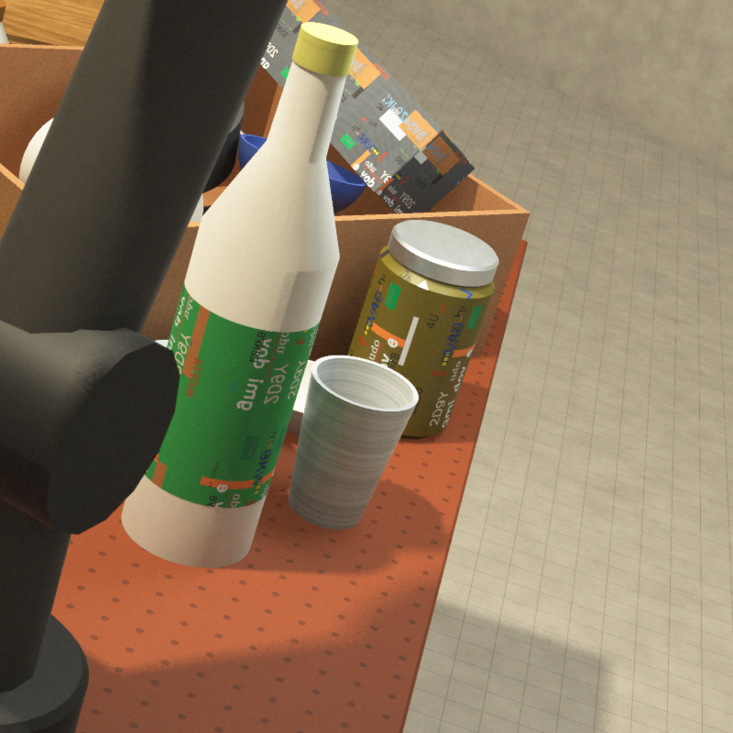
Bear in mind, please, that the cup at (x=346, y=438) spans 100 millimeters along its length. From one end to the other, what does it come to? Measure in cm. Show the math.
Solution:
Real size = 10.0 cm (your figure)
So the length is 10.0 cm.
